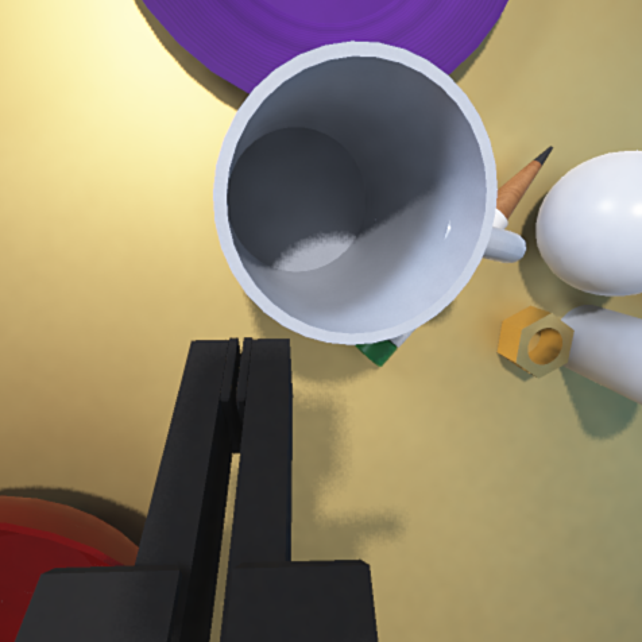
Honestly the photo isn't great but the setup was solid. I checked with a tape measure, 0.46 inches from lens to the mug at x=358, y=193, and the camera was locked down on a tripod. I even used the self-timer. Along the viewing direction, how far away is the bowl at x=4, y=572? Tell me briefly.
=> That's 8.7 inches.
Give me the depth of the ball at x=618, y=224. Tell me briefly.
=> Its depth is about 7 inches.
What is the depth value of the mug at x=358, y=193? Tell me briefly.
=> It looks closer to 8.1 inches, so I'd double-check that 0.46 inches.
